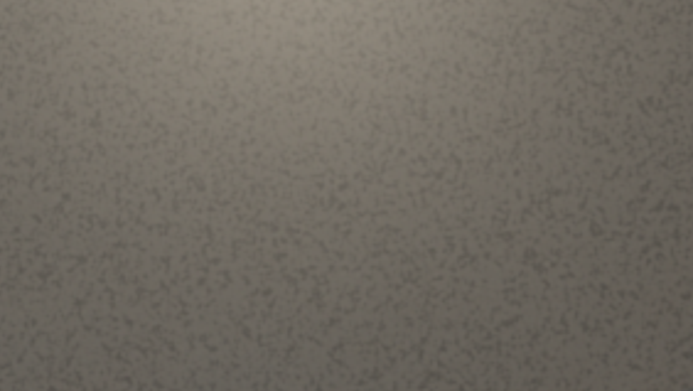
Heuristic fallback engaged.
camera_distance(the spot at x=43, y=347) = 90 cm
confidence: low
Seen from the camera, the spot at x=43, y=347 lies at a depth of 27.8 cm.
